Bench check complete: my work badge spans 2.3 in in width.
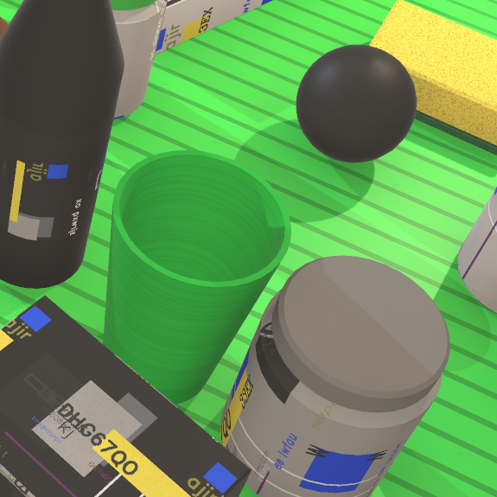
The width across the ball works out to 2.7 in.
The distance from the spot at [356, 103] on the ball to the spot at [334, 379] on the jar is 9.4 in.
